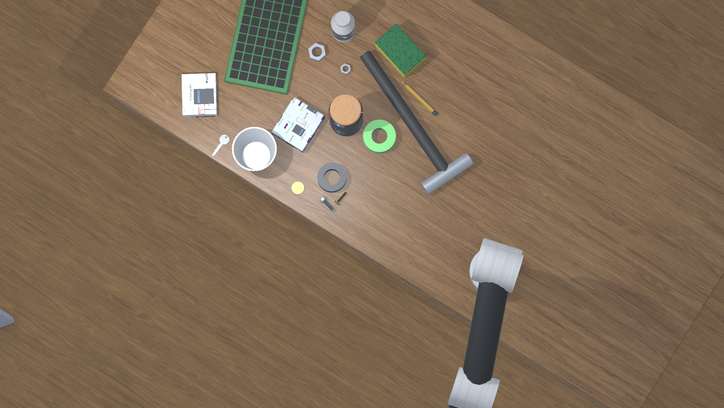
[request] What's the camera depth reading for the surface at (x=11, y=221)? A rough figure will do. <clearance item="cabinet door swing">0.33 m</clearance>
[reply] Approximately 5.7 m.
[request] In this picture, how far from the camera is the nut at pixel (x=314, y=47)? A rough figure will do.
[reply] It's about 4.8 m away.
